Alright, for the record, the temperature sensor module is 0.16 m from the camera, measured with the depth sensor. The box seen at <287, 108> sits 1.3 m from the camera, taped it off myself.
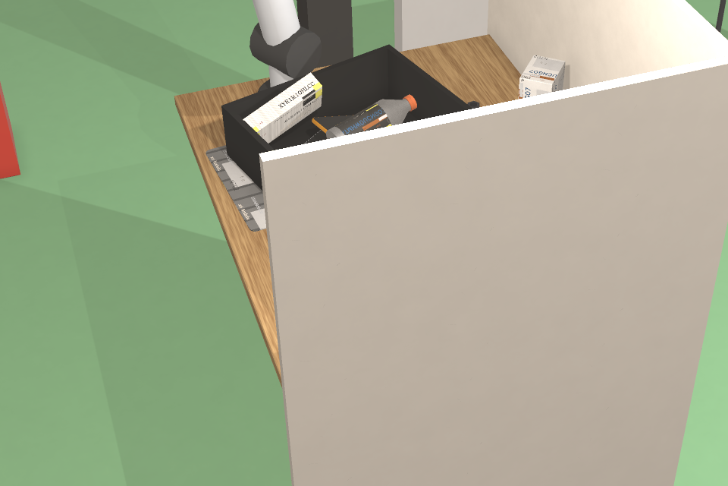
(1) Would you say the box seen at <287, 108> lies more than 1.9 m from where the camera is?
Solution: No
